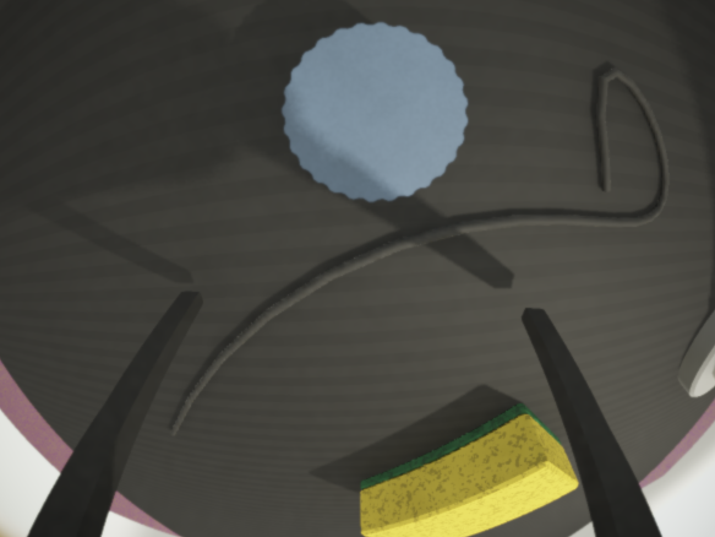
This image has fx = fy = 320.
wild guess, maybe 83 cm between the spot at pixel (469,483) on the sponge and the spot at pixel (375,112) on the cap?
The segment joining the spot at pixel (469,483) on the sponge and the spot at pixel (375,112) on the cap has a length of 15.6 cm.
